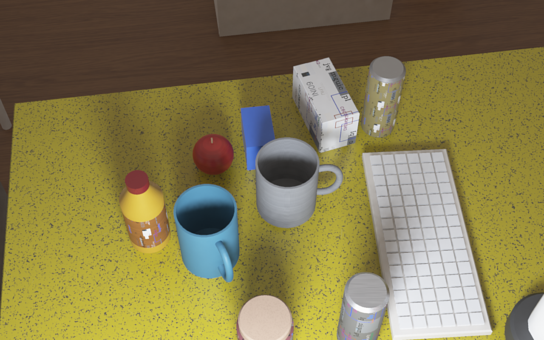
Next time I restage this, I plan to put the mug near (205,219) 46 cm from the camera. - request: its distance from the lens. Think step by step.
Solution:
True size ≈ 7.9 cm
Opposite edges: (177, 235), (238, 231)
Size in pixels = √((238 - 177)² + (235 - 231)²) = 61 px
Focal length ≈ 750 px
Depth = focal length · true size / size in pixels = 750 · 7.9 / 61 = 97.1 cm
